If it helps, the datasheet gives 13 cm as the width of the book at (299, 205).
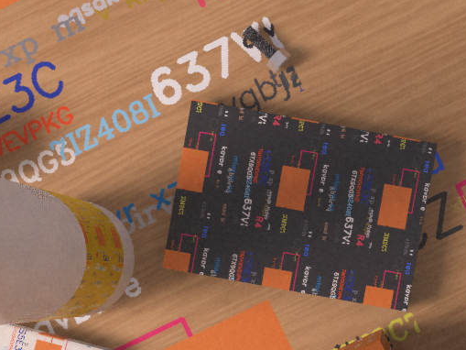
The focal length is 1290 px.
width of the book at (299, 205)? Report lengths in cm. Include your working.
True span = 13.0 cm (your figure)
Answer: 13.0 cm
